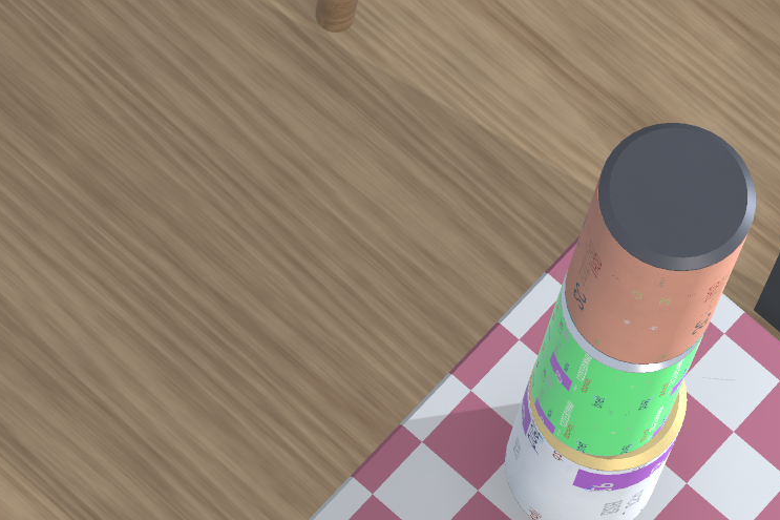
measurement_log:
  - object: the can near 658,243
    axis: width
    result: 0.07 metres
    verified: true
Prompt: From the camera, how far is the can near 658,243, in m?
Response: 2.01 metres

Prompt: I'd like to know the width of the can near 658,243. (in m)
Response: 0.07 metres

